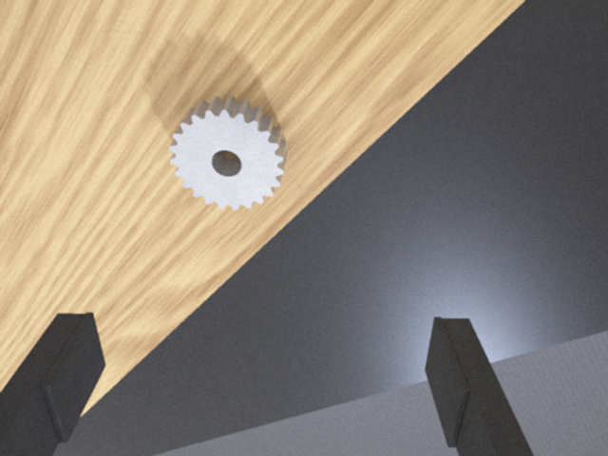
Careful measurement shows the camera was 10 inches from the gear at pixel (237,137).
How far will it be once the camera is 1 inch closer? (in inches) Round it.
That would be 9 inches.
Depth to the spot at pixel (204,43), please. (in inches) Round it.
Depth: 10 inches.
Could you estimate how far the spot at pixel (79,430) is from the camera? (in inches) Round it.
That's 20 inches.
